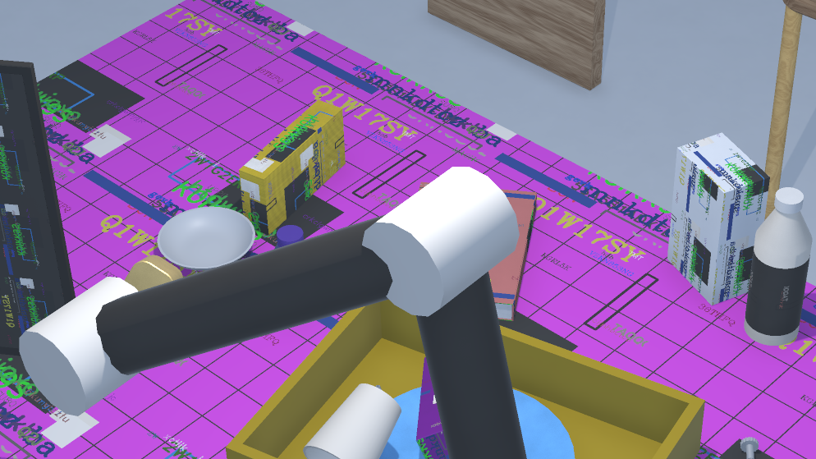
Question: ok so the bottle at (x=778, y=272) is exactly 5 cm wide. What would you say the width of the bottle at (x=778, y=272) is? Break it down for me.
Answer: Real size ≈ 5.0 cm (from the question)
There's nothing to calculate: the width is 5.0 cm.
